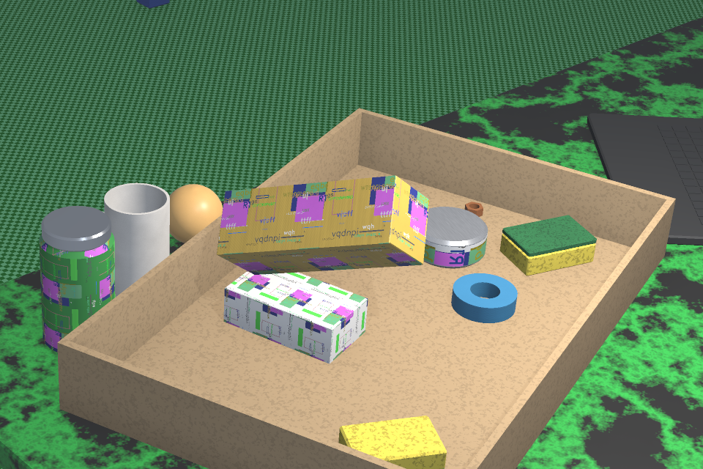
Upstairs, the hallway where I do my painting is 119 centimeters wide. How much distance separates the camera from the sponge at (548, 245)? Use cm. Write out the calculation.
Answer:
Physical span ≈ 10.1 cm
Edges: (504, 254), (593, 236)
Apparent span = sqrt((593 - 504)^2 + (254 - 236)^2) = 91 px
Focal length ≈ 1530 px
Distance = focal length * physical span / apparent span = 1530 * 10.1 / 91 = 169.8 cm
